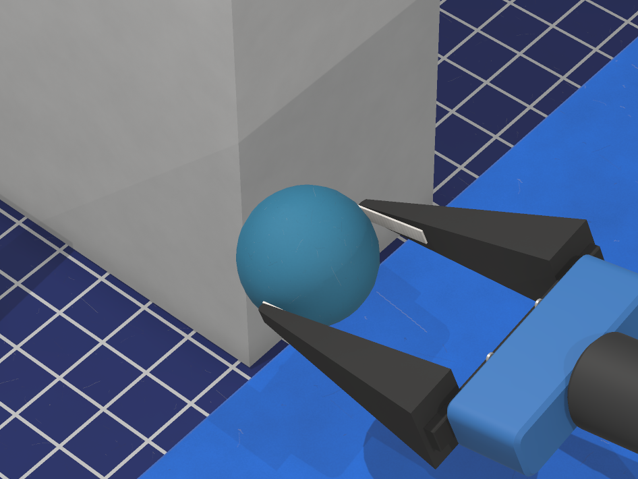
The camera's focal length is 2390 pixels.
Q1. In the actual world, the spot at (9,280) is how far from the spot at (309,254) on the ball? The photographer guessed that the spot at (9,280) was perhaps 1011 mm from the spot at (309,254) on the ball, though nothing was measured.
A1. About 1211 mm apart.

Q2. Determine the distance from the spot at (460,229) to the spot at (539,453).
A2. Estimated: 130 mm.

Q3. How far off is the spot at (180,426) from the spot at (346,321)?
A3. approx 916 mm

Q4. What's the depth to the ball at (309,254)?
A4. Looks like 1075 mm.

